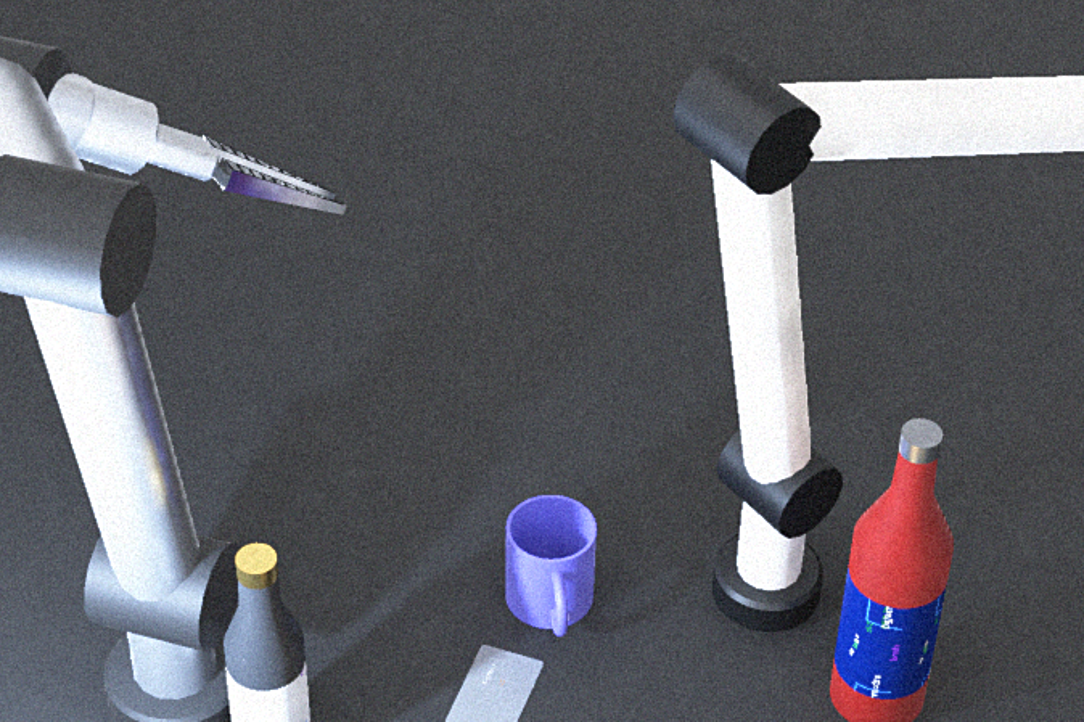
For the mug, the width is 0.07m.
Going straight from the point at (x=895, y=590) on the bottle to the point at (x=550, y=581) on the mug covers 0.3m.
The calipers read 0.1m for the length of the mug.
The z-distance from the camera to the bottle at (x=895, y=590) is 1.73m.
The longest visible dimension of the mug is 0.1m.
